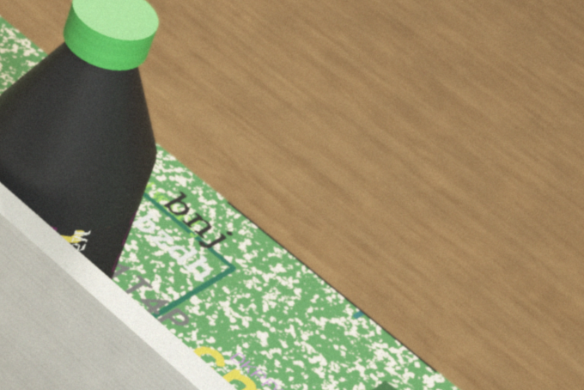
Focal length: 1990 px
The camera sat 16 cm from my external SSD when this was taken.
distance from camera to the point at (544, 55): 276.1 cm
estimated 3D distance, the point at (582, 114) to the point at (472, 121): 18.4 cm
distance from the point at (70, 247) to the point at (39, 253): 1.1 cm
